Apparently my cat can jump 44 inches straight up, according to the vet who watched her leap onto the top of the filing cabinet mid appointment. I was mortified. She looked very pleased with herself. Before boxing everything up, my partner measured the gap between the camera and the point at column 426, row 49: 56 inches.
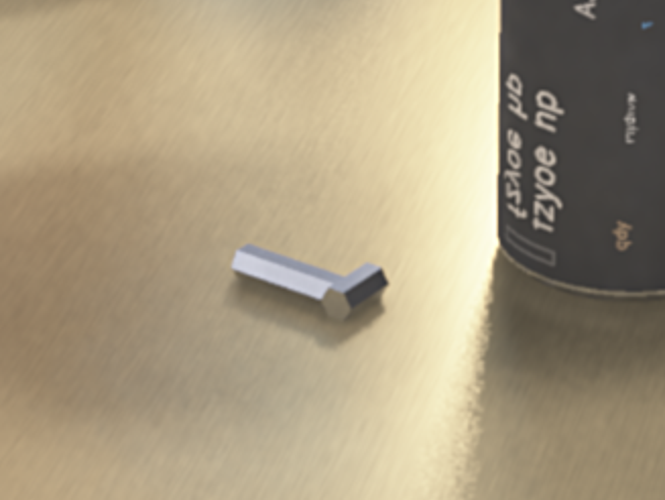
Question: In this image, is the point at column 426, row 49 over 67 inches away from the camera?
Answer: no

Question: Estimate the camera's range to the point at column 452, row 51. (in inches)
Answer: The depth of the point at column 452, row 51 is 56 inches.

